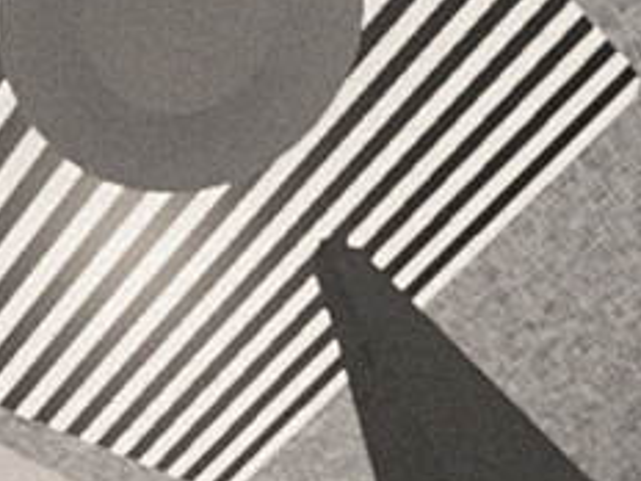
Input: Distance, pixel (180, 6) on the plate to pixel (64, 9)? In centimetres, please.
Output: 5.1 cm
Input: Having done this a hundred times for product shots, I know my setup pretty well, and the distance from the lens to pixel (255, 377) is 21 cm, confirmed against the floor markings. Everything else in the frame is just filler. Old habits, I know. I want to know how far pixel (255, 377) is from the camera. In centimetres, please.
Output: 21 cm
